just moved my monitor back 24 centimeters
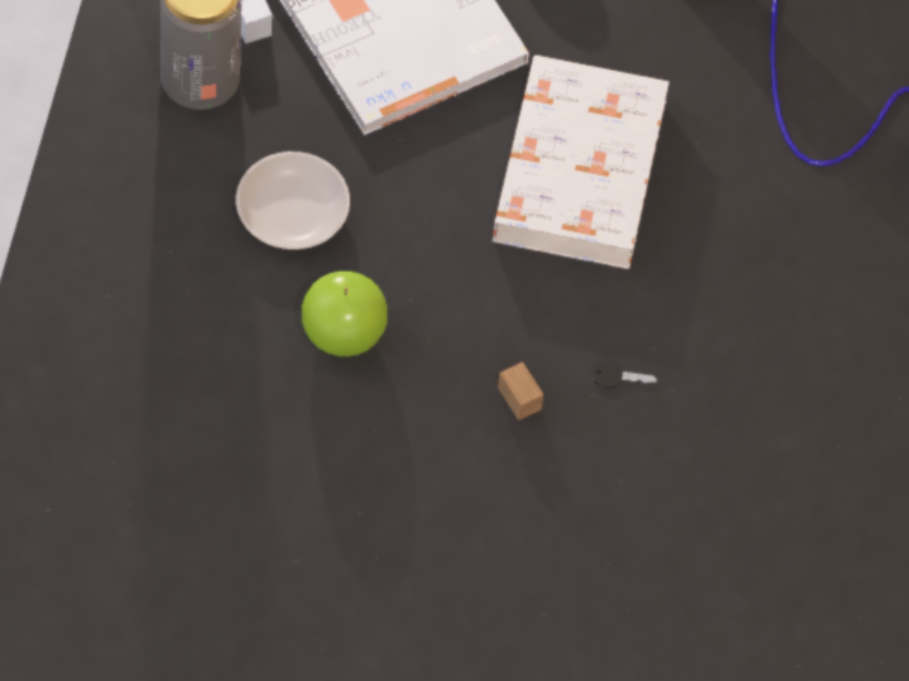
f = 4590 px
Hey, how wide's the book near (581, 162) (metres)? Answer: 0.12 meters, roughly.
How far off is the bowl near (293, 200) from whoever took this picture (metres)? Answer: About 4.09 meters.
